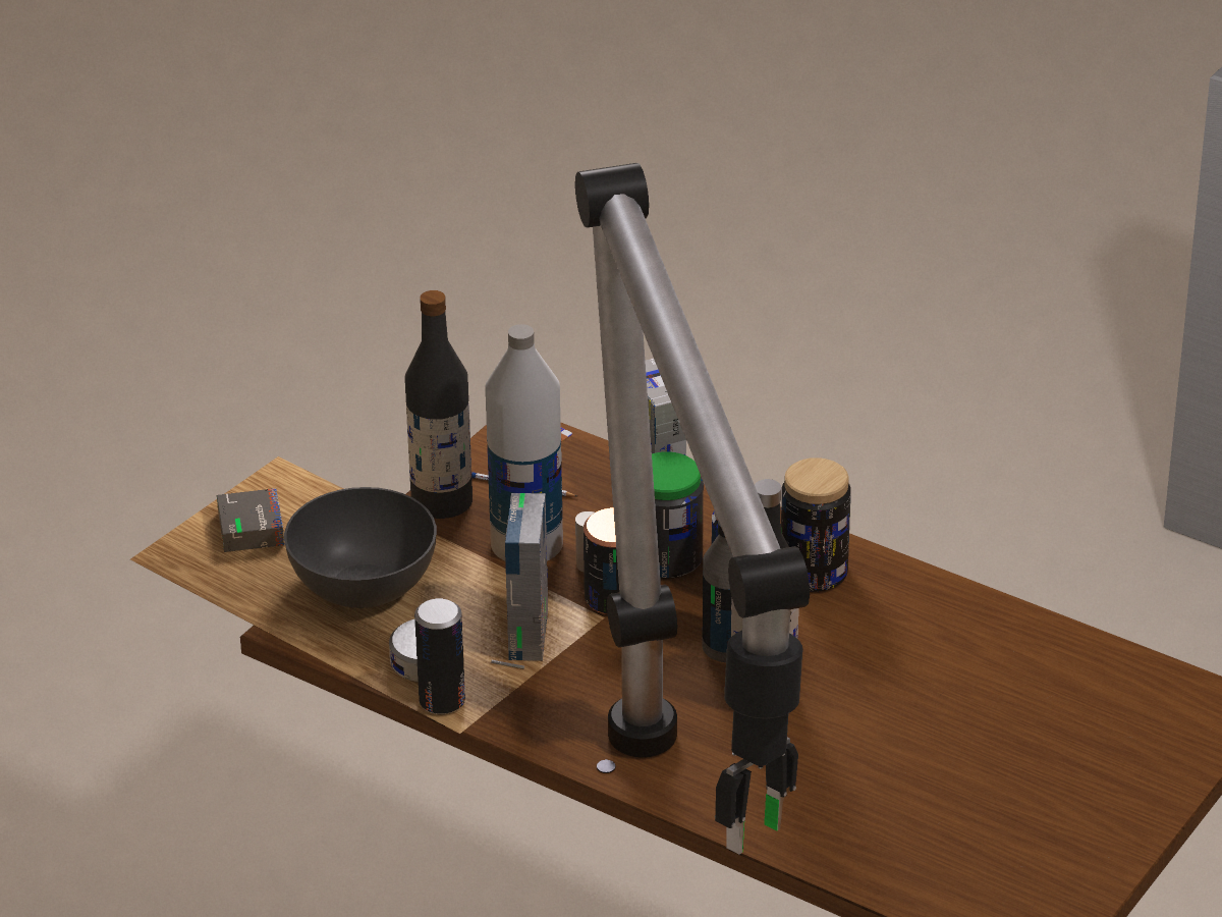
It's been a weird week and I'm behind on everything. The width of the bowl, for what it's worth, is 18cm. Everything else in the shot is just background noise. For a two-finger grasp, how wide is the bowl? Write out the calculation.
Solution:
Real span ≈ 18.0 cm, as given
No estimate is needed, so the answer is 18.0 cm.
